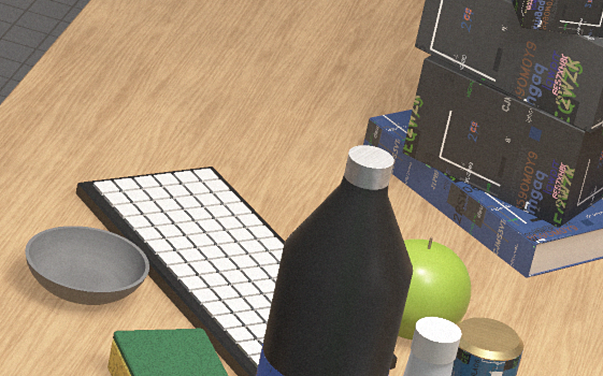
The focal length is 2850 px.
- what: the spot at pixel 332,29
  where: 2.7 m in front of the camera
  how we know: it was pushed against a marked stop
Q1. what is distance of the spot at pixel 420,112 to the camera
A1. That's 2.41 m.

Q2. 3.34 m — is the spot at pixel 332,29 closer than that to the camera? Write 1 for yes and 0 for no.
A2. 1

